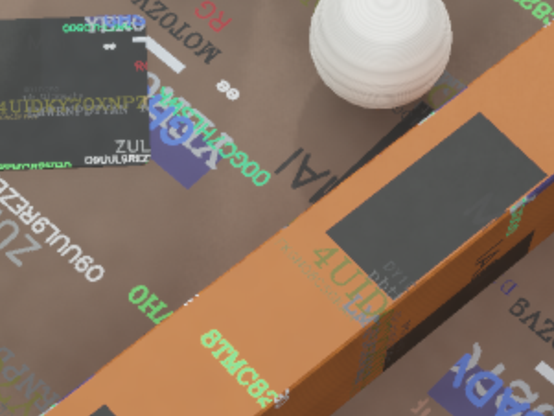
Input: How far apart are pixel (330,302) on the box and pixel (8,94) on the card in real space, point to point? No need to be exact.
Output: The 3D distance between pixel (330,302) on the box and pixel (8,94) on the card comes to 5 inches.
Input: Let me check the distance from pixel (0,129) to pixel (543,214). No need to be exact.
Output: Between pixel (0,129) and pixel (543,214), the distance is 7 inches.
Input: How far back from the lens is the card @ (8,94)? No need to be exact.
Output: The z-distance from the camera to the card @ (8,94) is 24 inches.
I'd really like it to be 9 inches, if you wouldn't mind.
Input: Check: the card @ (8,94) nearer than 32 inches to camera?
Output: yes
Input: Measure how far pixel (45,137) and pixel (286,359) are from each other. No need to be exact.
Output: The segment joining pixel (45,137) and pixel (286,359) has a length of 5 inches.
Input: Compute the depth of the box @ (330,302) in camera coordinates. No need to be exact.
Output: The z-distance from the camera to the box @ (330,302) is 21 inches.
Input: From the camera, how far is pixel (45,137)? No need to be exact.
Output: The range from the camera to pixel (45,137) is 24 inches.
